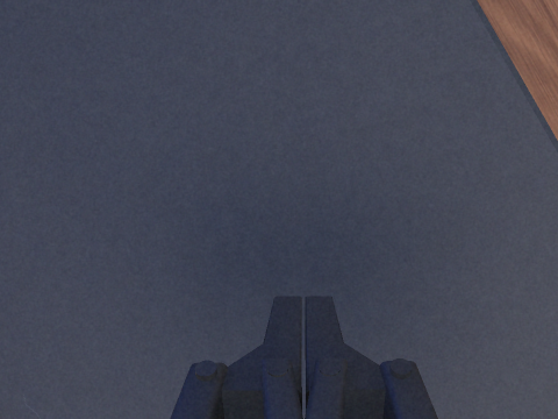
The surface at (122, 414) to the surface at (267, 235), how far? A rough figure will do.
10 cm.

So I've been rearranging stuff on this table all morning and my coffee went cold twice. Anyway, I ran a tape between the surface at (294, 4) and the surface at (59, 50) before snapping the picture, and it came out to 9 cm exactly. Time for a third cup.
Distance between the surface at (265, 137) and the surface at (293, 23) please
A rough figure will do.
4 cm.

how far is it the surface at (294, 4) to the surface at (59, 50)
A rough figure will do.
9 cm.

